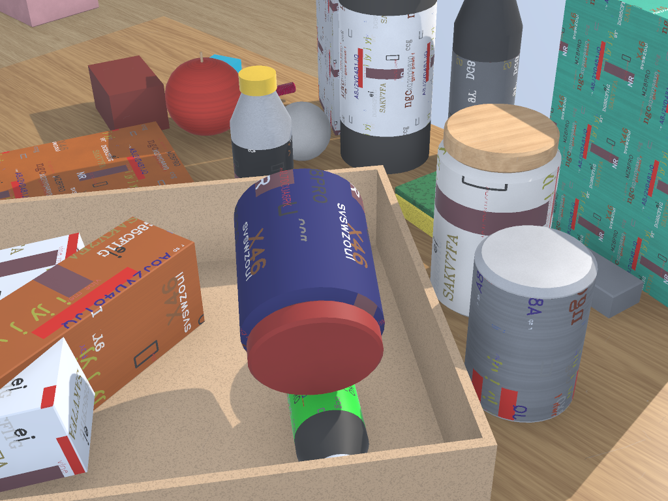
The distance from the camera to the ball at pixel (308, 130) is 0.826 m.
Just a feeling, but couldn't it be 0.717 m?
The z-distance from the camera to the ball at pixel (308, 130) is 0.826 m.
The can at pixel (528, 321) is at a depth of 0.52 m.
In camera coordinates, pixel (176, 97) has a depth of 0.866 m.
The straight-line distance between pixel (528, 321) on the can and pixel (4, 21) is 3.423 m.
